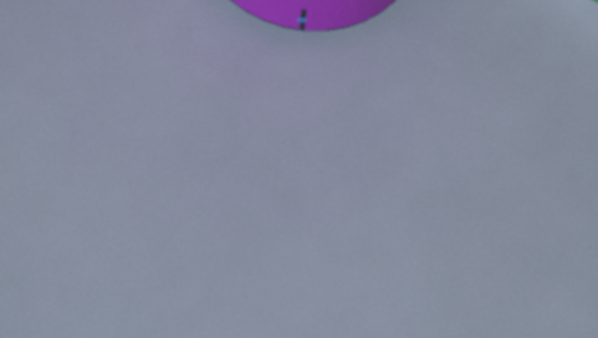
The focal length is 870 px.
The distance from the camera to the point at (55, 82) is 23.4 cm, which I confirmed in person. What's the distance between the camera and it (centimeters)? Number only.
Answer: 23.4
